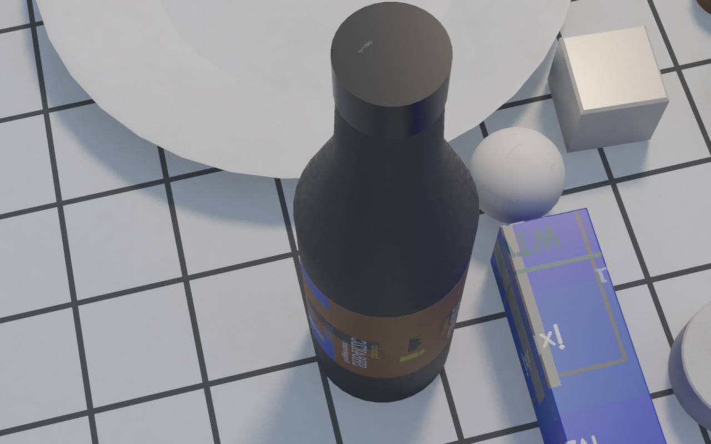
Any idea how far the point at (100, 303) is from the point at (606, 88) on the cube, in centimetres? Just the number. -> 24.2
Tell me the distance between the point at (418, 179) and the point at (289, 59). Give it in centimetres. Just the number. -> 24.2
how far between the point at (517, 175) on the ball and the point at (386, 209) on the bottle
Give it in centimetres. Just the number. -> 16.3
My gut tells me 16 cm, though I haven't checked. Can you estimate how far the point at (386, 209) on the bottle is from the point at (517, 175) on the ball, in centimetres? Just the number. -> 16.3
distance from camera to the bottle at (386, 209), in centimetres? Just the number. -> 31.8
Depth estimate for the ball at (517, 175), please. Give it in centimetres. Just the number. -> 47
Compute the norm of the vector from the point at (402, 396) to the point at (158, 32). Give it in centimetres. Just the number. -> 21.4
